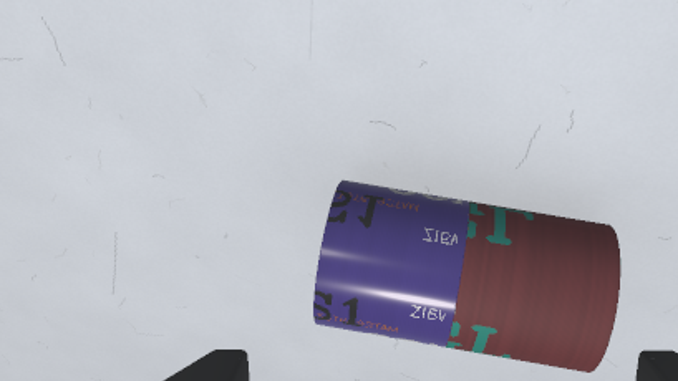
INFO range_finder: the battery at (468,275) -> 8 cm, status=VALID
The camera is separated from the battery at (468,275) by 8 cm.
